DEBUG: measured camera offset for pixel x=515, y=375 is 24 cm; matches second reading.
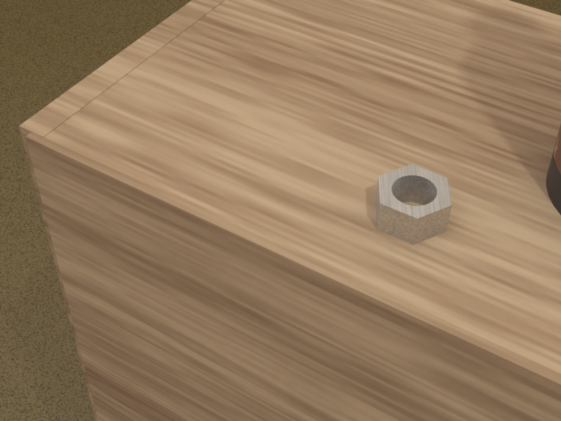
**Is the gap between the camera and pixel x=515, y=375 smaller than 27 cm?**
Yes

